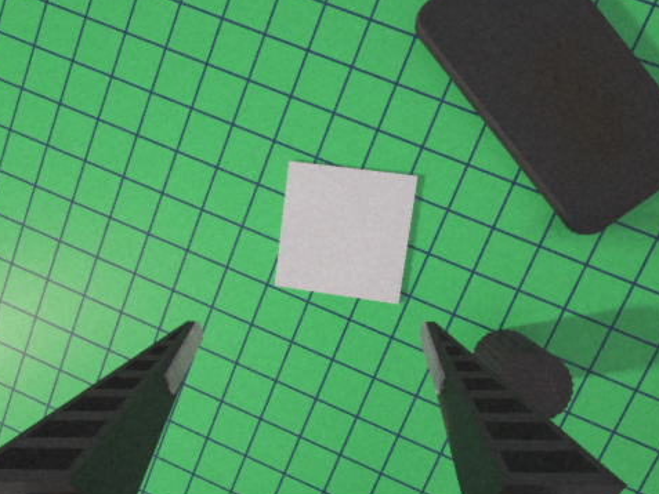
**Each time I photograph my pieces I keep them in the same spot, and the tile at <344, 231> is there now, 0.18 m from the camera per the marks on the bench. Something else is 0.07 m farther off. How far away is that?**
That would be 0.25 m.

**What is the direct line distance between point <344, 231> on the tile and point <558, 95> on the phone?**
It comes to 0.131 m.

